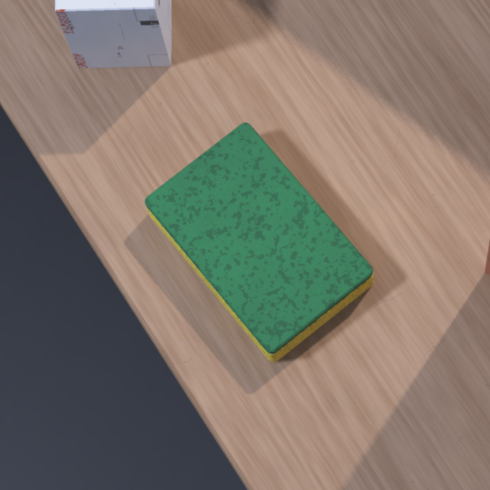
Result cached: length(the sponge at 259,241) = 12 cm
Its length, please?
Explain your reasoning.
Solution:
True span = 12.0 cm (as stated)
So the length is 12.0 cm.
